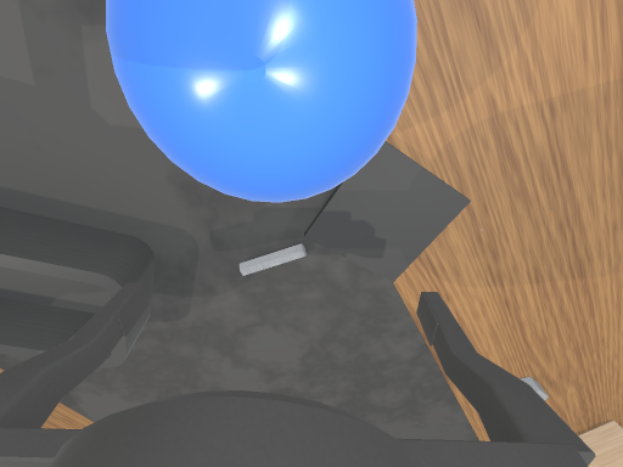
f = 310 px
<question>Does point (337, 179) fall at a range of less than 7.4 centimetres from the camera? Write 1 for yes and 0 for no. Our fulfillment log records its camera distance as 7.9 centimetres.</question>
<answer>0.</answer>
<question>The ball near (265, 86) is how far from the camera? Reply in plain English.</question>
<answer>The camera is 5.3 centimetres from the ball near (265, 86).</answer>
